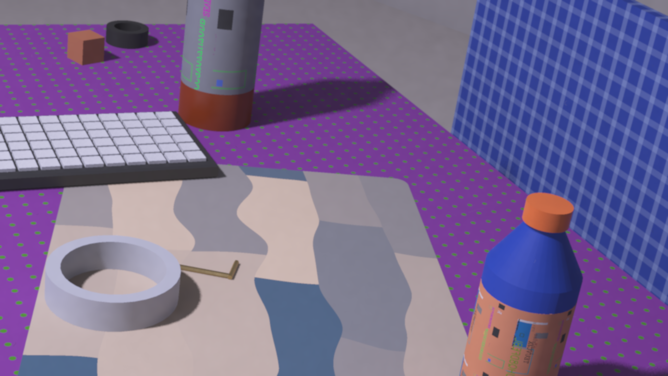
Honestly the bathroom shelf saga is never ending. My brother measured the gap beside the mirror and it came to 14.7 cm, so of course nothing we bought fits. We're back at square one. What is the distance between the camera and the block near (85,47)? Roughly 122.7 cm
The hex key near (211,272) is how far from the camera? Roughly 85.7 cm
